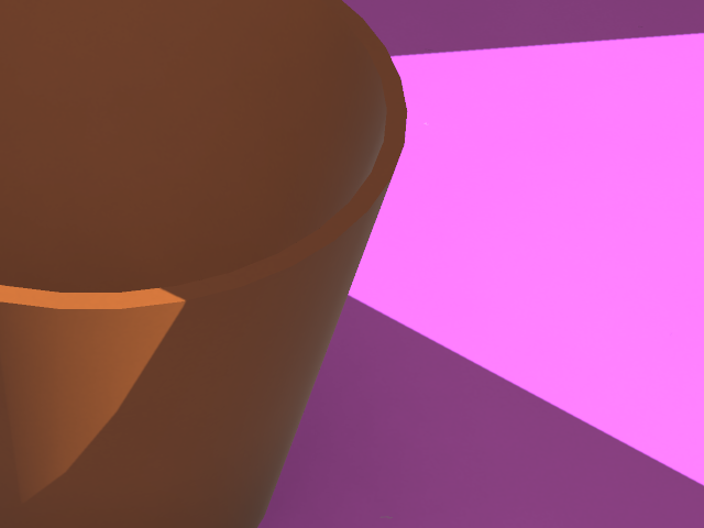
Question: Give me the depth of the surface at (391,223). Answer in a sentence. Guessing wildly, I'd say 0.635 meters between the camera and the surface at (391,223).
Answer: Its depth is about 0.37 meters.

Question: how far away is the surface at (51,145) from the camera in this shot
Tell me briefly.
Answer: Looks like 0.314 meters.

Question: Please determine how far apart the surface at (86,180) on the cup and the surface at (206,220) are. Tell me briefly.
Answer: About 0.022 meters apart.

